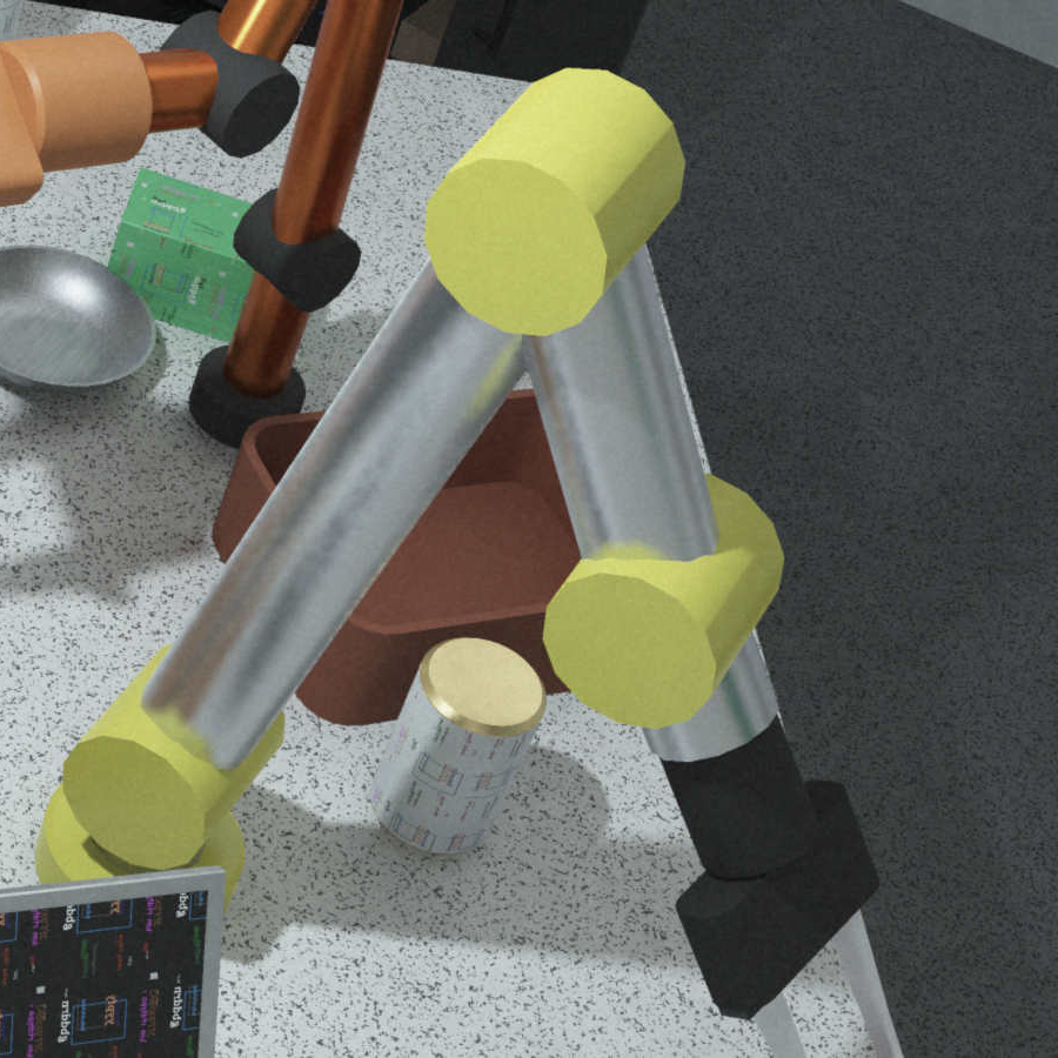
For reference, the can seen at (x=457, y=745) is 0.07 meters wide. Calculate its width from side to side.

0.07 meters

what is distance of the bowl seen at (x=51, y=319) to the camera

around 1.98 meters

